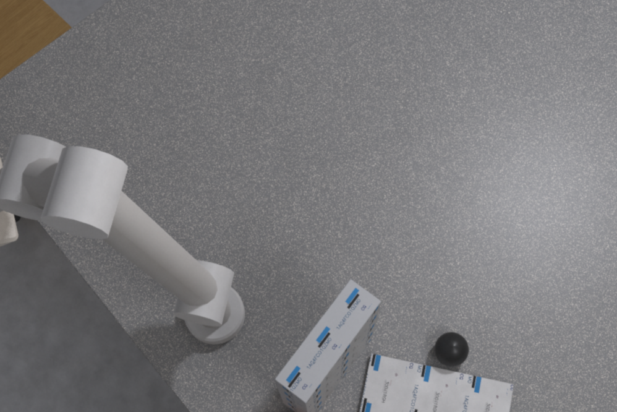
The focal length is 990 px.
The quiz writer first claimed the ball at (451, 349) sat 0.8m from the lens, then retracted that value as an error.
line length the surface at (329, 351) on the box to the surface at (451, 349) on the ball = 0.31m
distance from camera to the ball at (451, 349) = 1.61m
